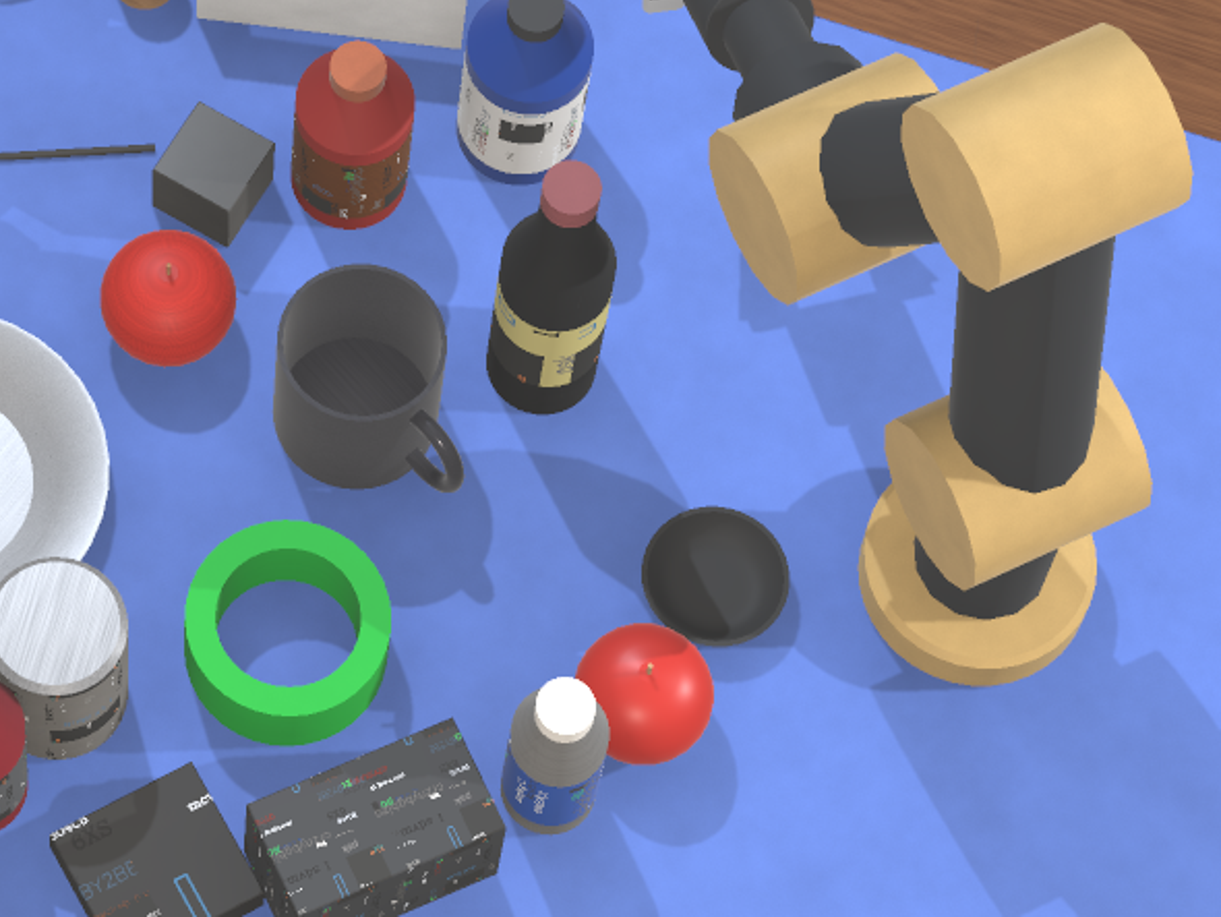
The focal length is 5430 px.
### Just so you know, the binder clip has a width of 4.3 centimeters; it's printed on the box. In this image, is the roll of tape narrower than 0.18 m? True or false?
true

